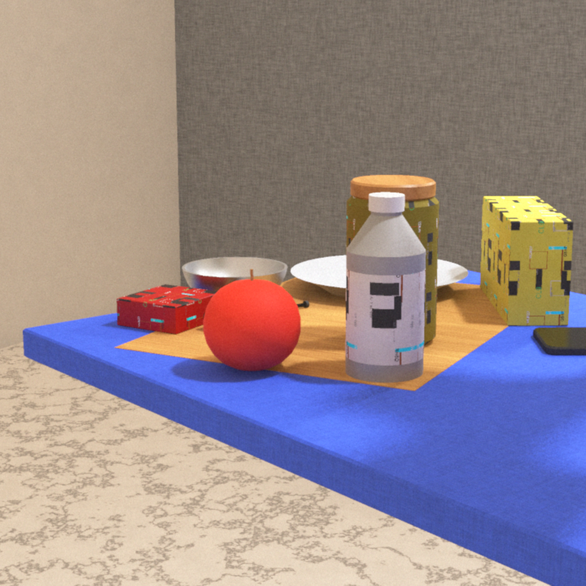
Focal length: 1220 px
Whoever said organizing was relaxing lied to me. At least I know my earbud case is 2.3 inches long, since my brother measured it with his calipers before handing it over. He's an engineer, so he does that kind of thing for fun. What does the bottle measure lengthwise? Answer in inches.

6.2

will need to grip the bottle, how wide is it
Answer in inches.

2.6

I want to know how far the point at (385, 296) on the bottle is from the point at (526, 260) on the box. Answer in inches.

9.8

